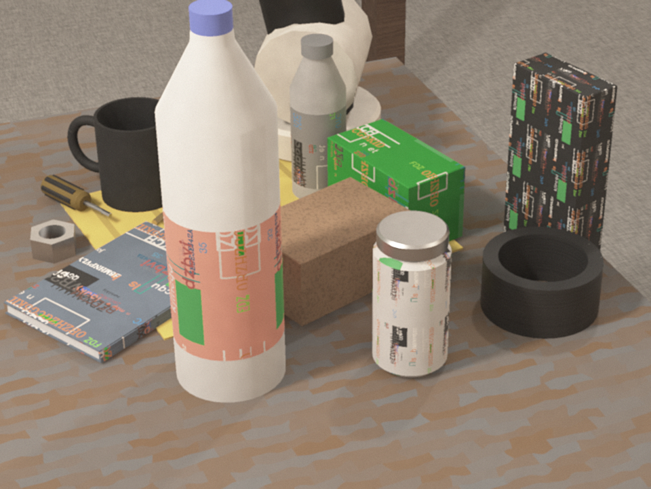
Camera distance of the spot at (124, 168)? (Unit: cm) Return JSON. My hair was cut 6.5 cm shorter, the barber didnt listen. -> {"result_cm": 134.4}
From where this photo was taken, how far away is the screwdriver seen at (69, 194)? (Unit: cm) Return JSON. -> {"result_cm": 136.4}
